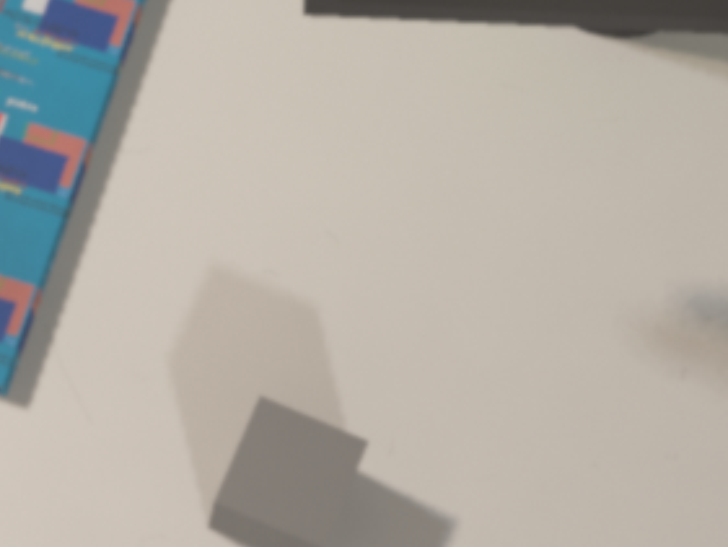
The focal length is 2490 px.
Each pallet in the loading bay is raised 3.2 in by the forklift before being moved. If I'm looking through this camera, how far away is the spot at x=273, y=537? 29.8 in.
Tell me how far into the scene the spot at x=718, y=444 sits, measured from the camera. 31.7 in.
